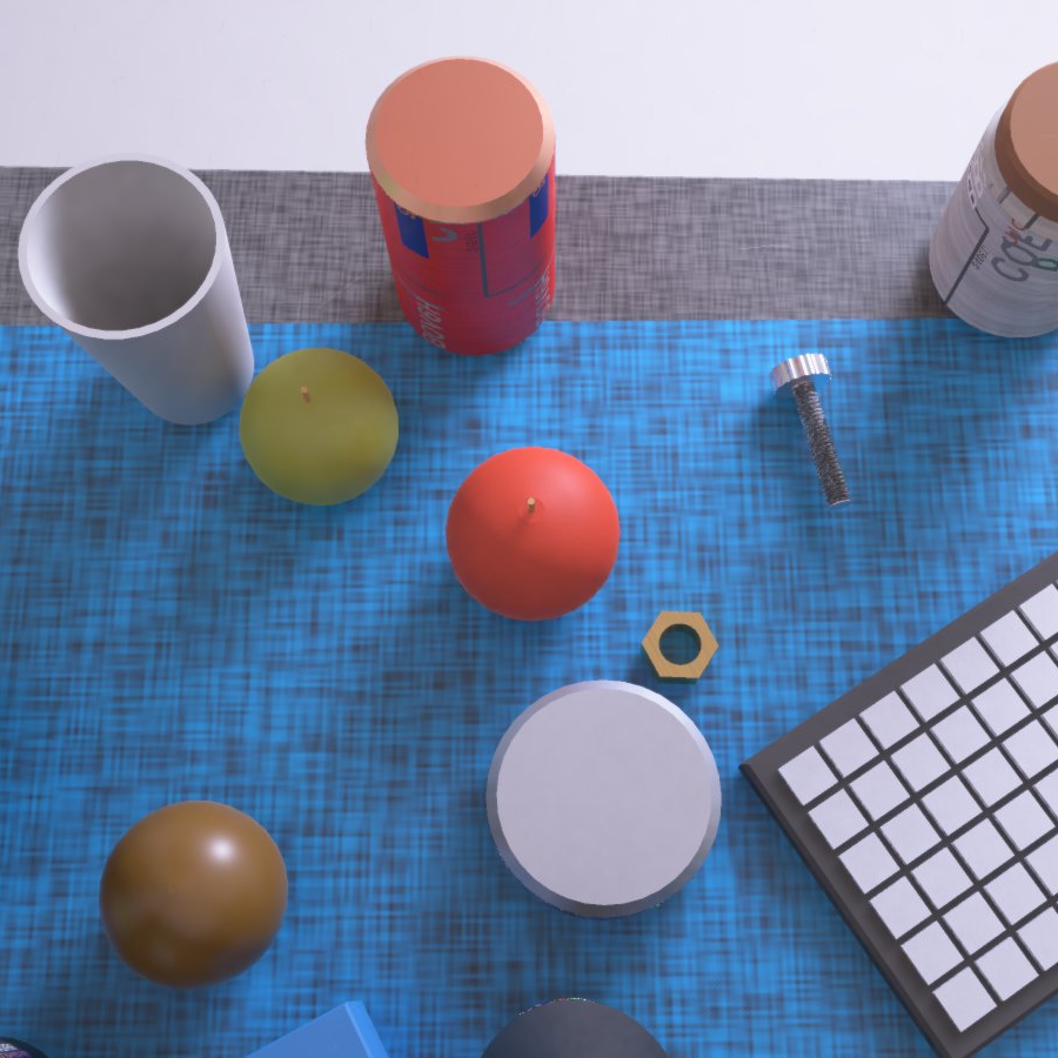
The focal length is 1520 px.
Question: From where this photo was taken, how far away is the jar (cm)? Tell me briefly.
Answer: Maybe 53.3 centimetres.

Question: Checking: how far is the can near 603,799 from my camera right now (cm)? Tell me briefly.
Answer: 54.4 centimetres or so.

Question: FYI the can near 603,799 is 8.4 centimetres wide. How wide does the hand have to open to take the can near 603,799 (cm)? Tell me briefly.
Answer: 8.4 centimetres wide.

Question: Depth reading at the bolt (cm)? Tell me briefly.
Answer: Depth: 61.2 centimetres.

